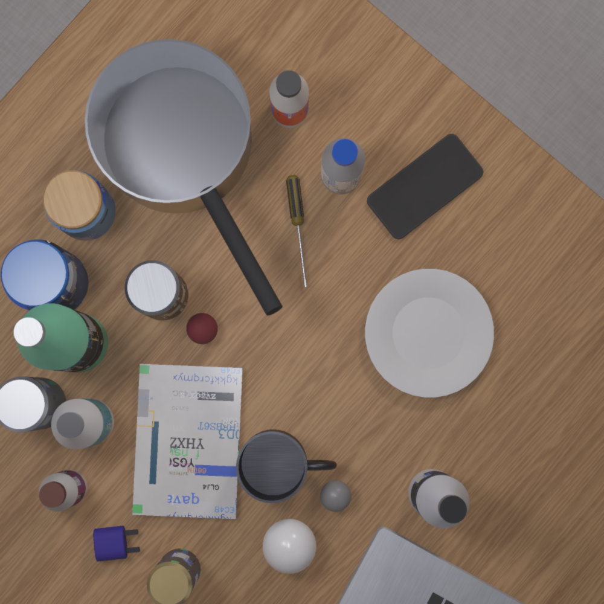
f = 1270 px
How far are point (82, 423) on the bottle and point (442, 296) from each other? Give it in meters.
0.5 meters
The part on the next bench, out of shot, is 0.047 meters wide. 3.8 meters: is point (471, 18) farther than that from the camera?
No
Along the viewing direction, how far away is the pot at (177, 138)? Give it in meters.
1.6 meters
